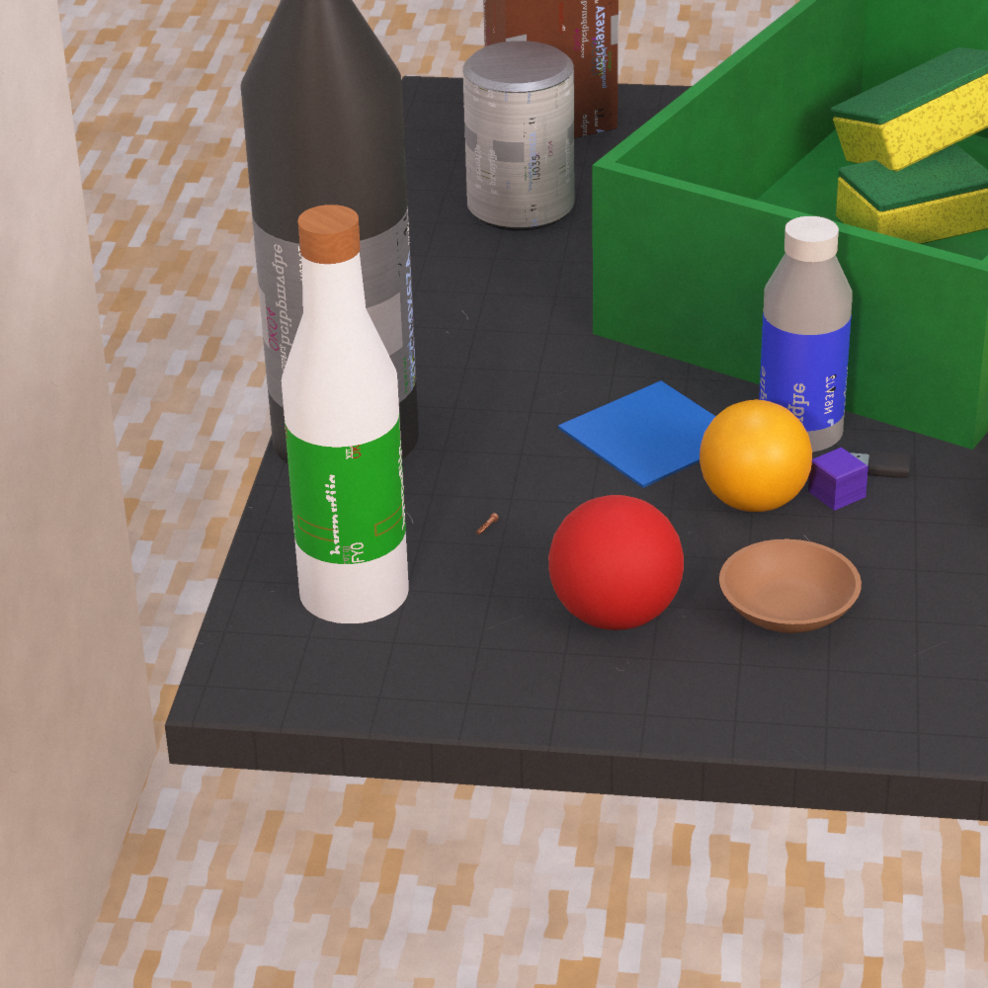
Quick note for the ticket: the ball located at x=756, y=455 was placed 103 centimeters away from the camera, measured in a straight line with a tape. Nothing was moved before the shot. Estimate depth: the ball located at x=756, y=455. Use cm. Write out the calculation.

Depth = 103.0 cm (given)
There's nothing to calculate: the depth is 103.0 cm.
